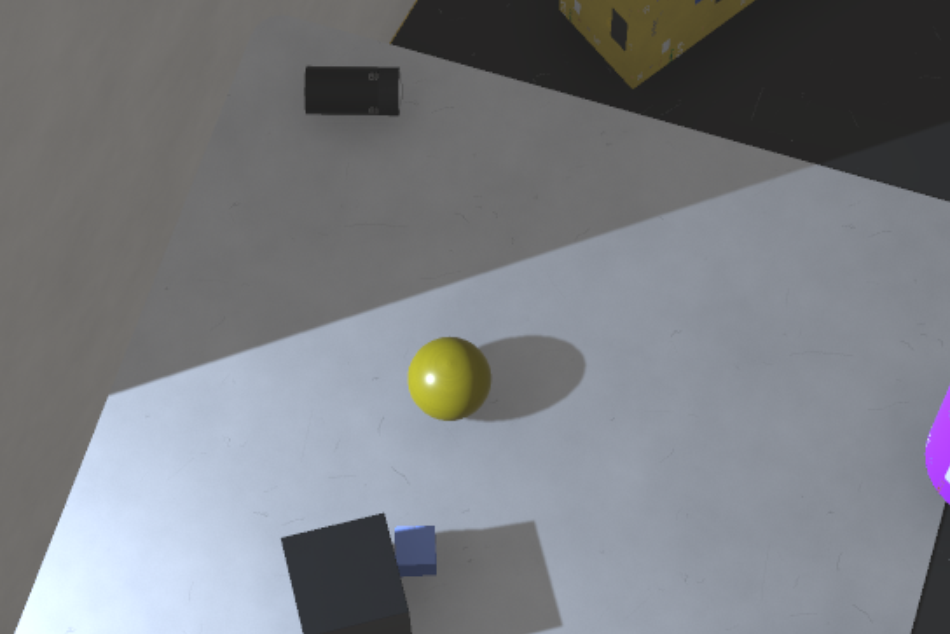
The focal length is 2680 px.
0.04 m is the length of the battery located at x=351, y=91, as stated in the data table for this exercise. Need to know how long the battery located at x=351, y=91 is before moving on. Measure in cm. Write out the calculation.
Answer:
Real size ≈ 4.0 cm (your figure)
There's nothing to calculate: the length is 4.0 cm.
